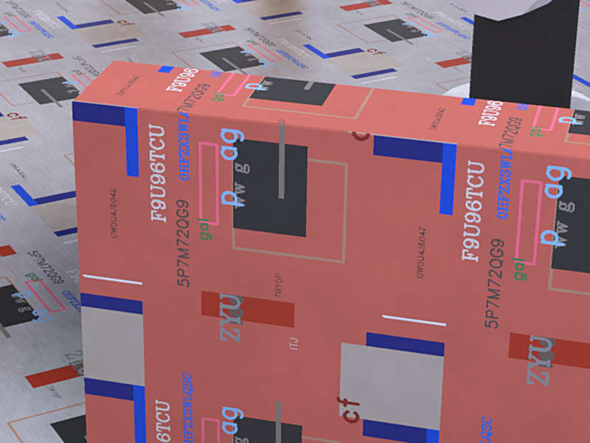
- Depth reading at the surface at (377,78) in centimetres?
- 141.3 cm
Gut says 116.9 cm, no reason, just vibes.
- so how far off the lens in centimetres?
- 141.3 cm
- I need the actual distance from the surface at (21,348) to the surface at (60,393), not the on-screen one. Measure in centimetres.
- 5.7 cm
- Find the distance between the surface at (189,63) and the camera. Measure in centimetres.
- 143.9 cm
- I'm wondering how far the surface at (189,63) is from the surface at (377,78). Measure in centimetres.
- 15.9 cm
